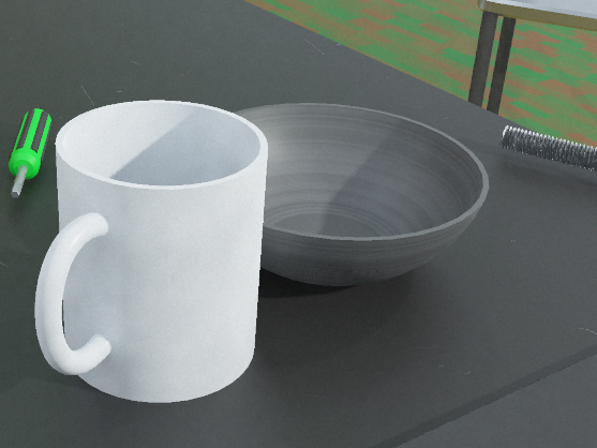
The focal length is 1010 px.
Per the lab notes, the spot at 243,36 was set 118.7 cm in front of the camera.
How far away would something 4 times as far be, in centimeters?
474.8 cm.
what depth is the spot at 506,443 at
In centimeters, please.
56.7 cm.
